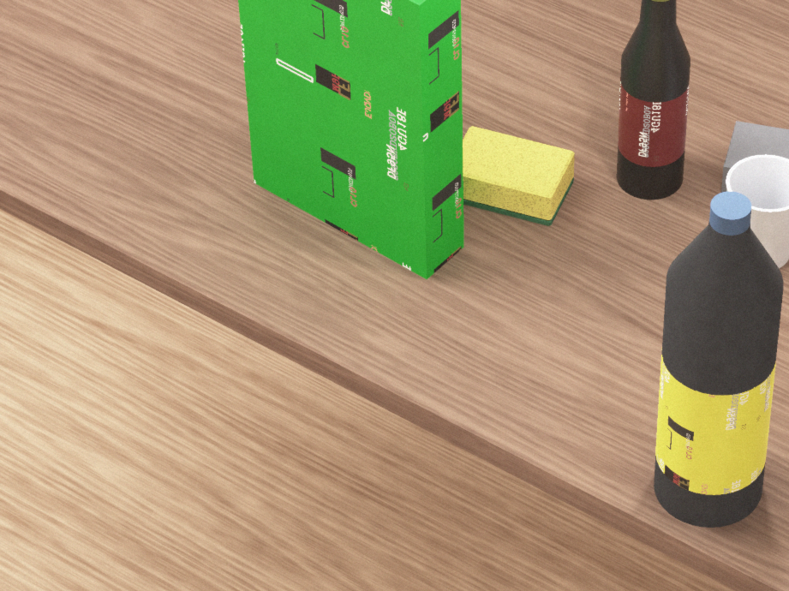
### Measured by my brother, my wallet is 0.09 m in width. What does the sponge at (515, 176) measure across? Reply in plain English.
0.1 m, roughly.

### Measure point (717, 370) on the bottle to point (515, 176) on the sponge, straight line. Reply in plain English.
That's roughly 0.43 m.

